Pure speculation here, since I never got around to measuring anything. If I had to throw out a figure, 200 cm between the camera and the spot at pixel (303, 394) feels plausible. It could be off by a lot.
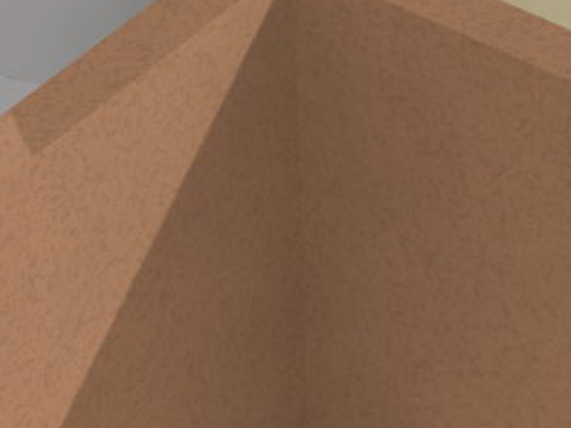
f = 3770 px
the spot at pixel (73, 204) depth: 49.2 cm
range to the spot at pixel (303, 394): 56.2 cm
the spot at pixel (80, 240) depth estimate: 49.7 cm
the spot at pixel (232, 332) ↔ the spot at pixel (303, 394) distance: 2.8 cm
